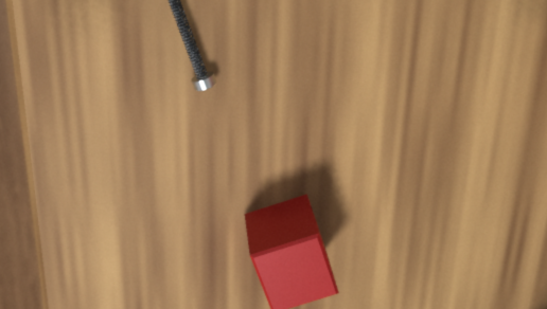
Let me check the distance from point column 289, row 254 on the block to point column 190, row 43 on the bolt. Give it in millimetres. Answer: 55
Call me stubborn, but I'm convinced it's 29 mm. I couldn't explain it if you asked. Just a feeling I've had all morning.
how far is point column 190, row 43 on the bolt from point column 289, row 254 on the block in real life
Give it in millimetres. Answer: 55
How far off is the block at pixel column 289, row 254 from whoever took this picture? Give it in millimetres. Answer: 182
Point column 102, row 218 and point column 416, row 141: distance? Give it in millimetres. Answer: 83
